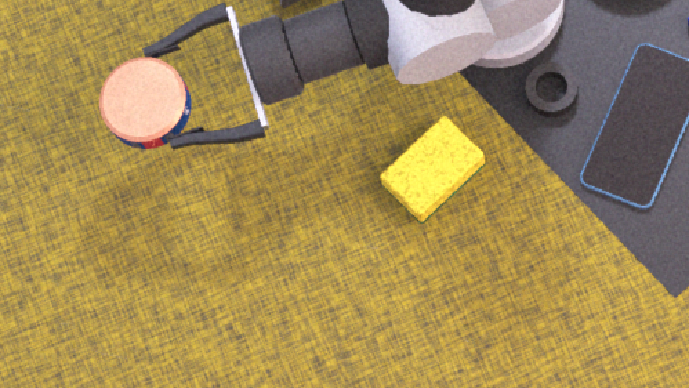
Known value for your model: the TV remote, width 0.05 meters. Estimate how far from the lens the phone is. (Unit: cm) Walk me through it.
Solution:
Real size ~ 7.7 cm
Edges: (608, 110), (678, 141)
Apparent size = sqrt((678 - 608)**2 + (141 - 110)**2) = 77 px
Focal length ~ 4230 px
Distance = focal length * real size / apparent size = 4230 * 7.7 / 77 = 423.0 cm
